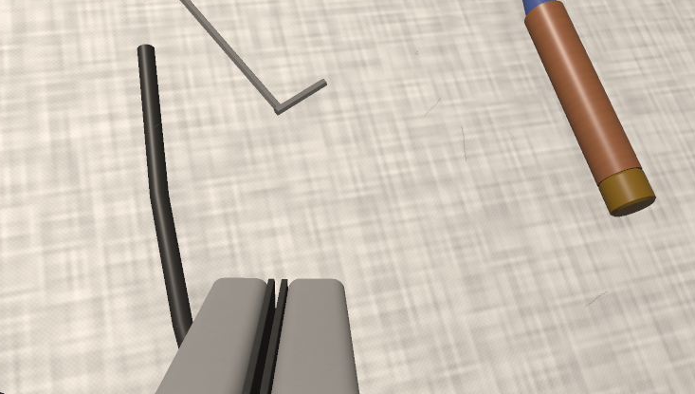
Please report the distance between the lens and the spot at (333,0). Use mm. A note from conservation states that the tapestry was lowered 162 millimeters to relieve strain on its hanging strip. approx. 279 mm
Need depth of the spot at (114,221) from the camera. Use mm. approx. 222 mm
